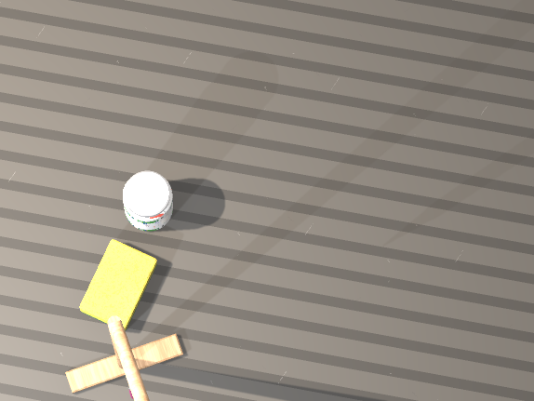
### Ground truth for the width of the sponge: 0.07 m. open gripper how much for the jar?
0.07 m

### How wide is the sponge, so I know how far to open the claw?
0.07 m

